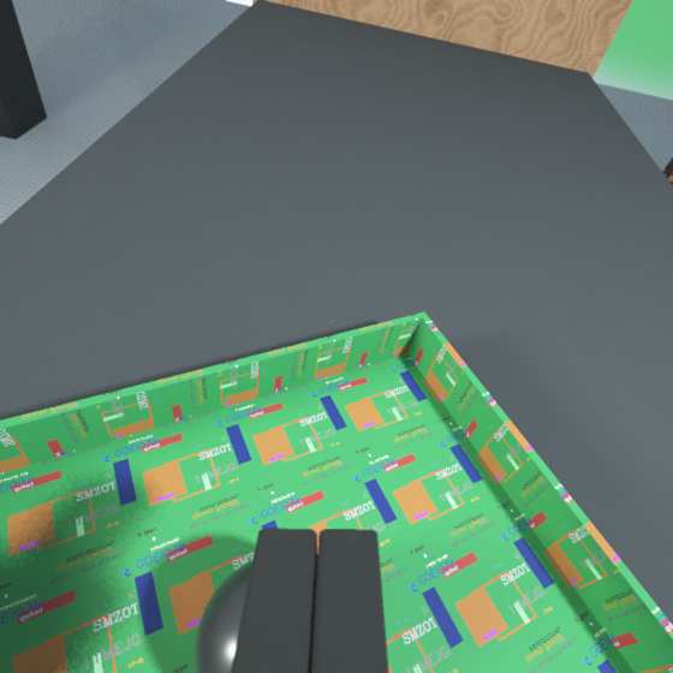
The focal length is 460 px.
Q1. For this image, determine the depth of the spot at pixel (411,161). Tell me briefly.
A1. It's roughly 502 mm from the lens.

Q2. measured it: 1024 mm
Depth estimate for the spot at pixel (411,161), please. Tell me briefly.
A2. That's given as 1024 mm.

